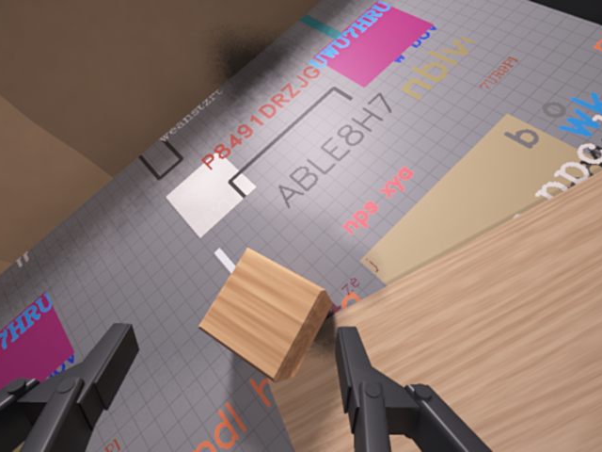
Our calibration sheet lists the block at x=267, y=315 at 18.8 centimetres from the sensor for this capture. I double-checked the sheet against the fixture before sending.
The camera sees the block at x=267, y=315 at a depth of 18.8 centimetres.
